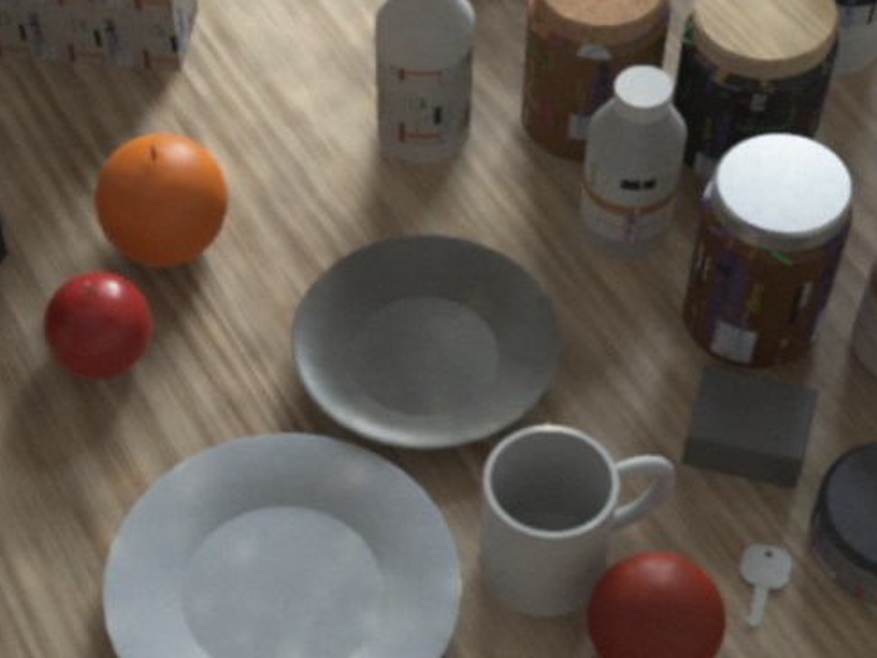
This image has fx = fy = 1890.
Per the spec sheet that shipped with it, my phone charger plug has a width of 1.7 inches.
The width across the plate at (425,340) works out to 6 inches.
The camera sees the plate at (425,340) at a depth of 42 inches.
